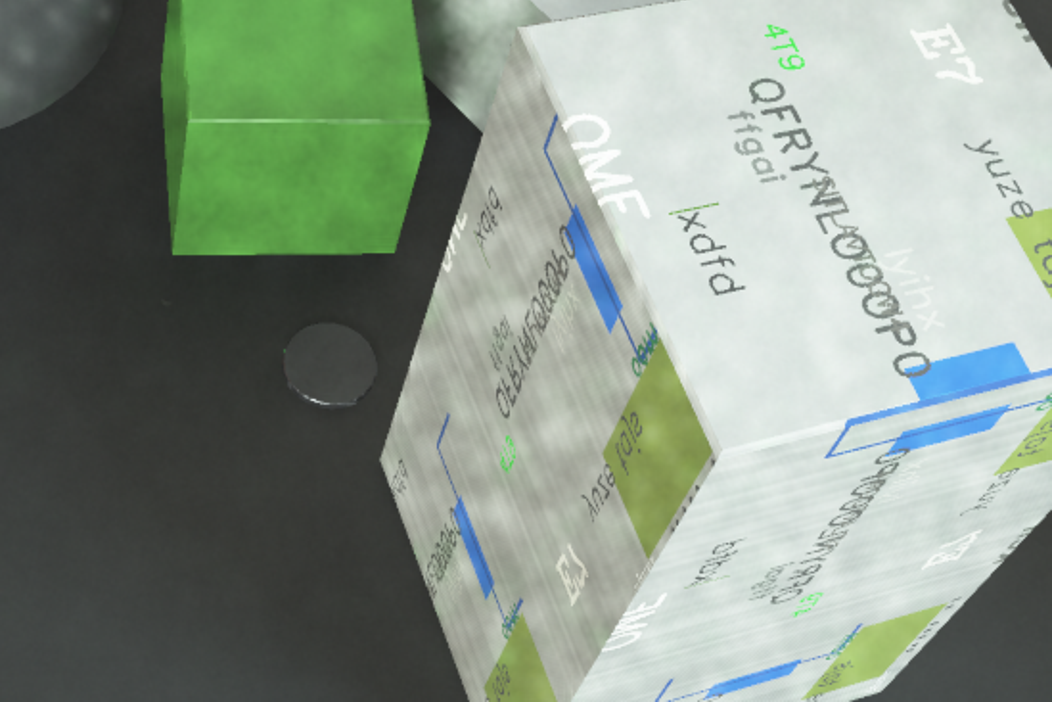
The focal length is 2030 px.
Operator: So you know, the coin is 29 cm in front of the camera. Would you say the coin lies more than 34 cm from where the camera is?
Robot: no
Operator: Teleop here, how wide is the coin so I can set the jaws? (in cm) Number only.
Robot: 1.3
